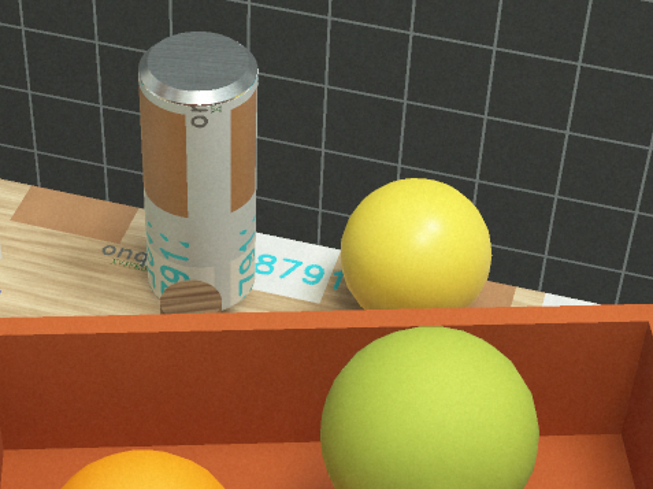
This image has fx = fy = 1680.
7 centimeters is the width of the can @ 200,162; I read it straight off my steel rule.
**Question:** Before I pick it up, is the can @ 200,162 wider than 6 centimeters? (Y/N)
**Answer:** Y

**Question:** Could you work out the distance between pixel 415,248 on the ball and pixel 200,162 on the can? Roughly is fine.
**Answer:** 14 centimeters

